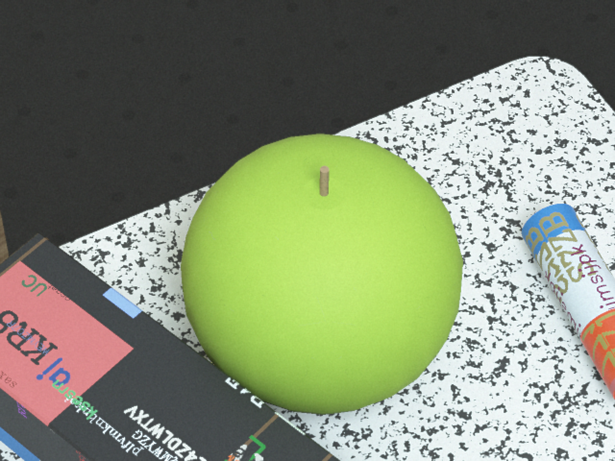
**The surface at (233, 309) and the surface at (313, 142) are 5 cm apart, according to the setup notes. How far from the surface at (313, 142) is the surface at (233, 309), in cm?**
5 cm

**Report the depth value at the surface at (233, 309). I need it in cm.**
~48 cm

